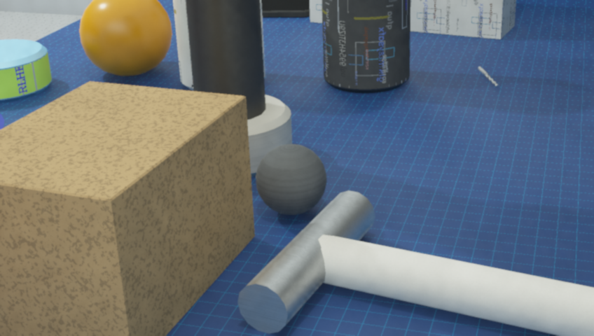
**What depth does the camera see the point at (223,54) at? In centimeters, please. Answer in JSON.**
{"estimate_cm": 56.9}

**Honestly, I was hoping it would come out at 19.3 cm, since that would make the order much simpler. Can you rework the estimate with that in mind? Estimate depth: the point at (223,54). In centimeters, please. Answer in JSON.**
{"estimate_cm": 56.9}

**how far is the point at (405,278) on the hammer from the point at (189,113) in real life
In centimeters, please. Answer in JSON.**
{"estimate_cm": 13.8}

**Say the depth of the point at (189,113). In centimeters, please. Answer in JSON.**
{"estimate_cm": 45.5}

